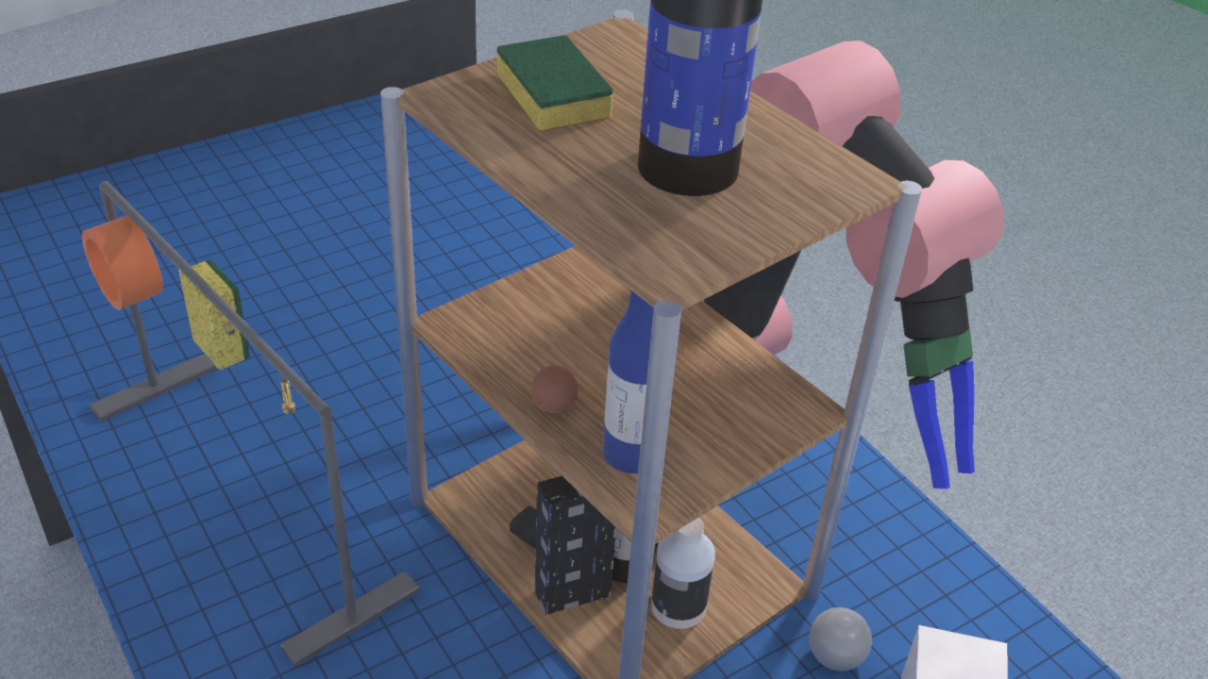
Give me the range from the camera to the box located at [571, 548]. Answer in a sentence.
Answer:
Its depth is about 136.6 cm.
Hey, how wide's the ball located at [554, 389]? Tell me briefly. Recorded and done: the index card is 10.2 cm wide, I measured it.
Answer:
The ball located at [554, 389]: about 4.6 cm.
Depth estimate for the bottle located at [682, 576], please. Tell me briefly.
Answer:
Depth: 136.3 cm.
